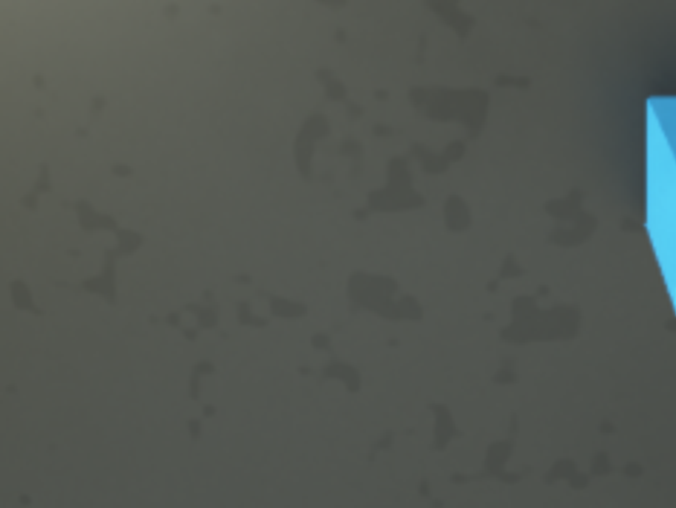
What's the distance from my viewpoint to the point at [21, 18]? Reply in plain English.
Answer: The depth is 170 mm.
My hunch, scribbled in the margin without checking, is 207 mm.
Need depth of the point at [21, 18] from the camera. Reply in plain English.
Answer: Somewhere near 170 mm.
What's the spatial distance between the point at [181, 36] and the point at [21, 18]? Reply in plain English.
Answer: They're about 23 mm apart.
